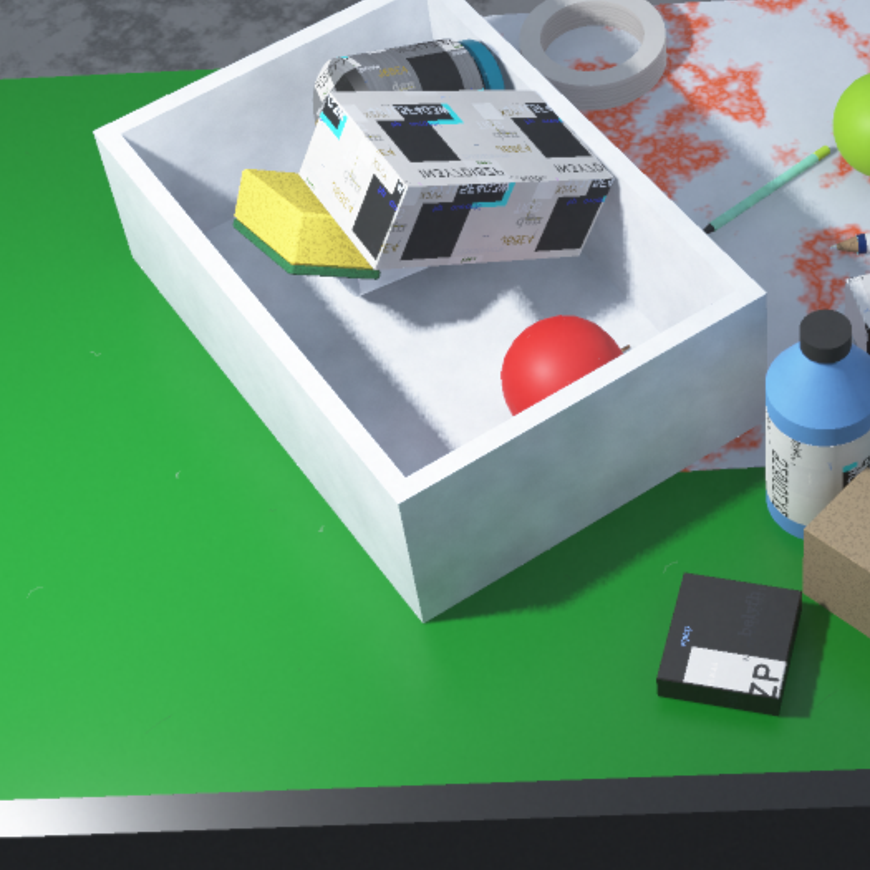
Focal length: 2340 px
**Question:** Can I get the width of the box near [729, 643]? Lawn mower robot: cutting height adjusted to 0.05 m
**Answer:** 0.07 m

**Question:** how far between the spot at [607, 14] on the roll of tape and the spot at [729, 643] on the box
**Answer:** 0.57 m

